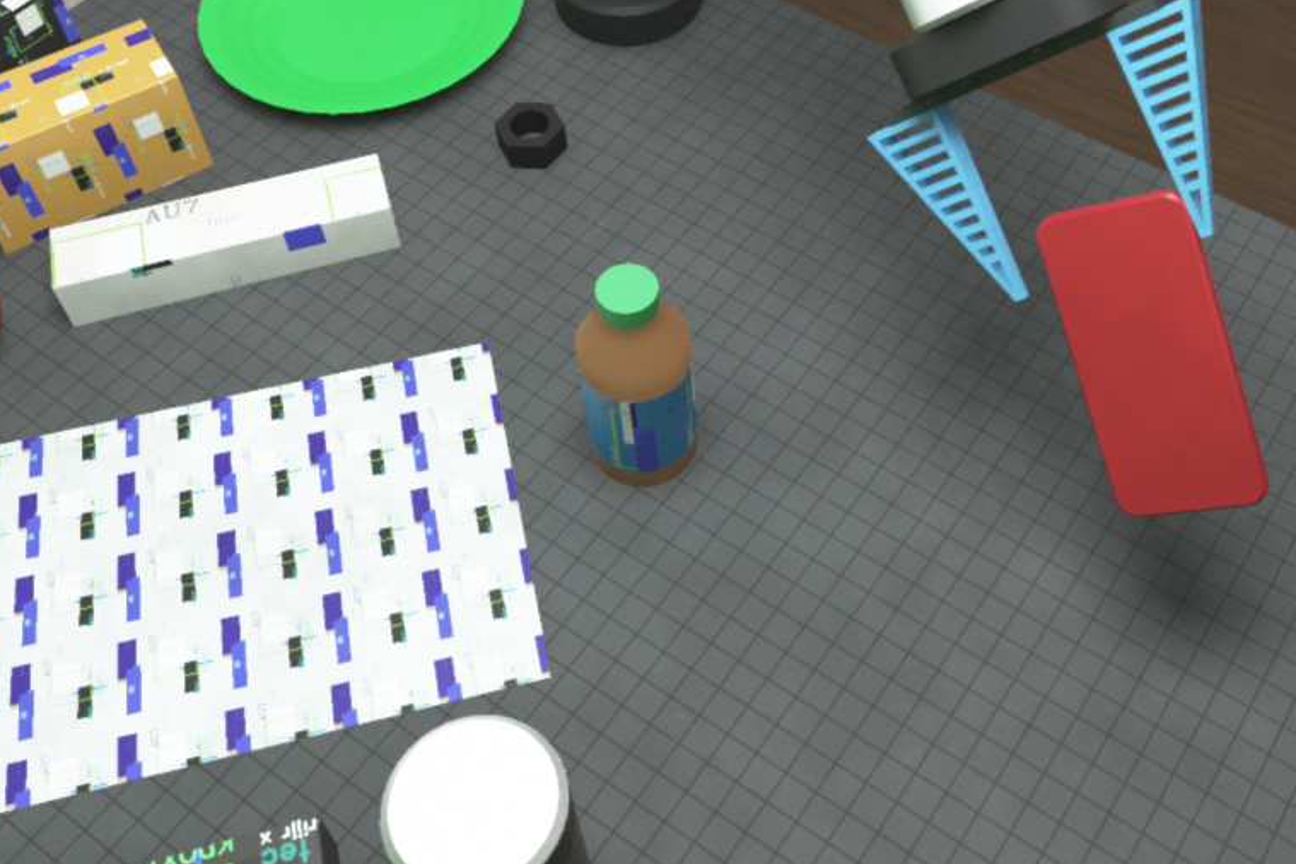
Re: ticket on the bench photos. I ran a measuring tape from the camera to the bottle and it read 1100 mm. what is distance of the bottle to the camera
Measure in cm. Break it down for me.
Depth = 110.0 cm, as given
No estimate is needed, so the answer is 110.0 cm.
